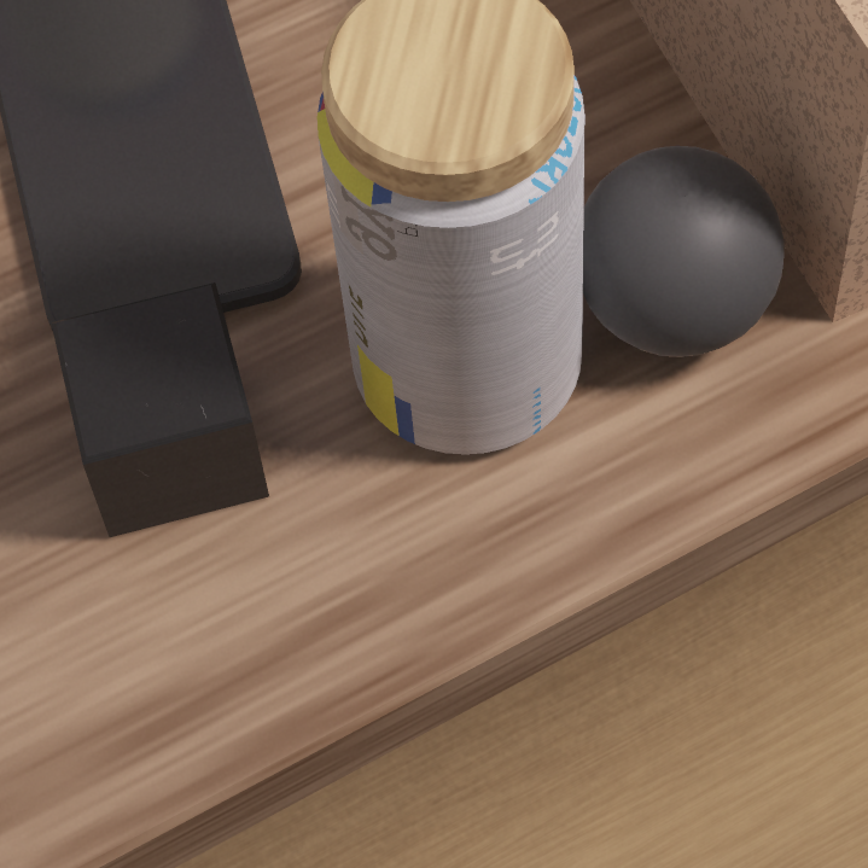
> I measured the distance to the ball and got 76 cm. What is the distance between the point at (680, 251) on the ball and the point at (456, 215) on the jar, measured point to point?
Measured in 3D, the distance from the point at (680, 251) on the ball to the point at (456, 215) on the jar is 10.8 cm.
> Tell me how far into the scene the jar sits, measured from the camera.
The jar is at a depth of 67.4 cm.
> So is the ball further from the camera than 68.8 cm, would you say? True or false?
True
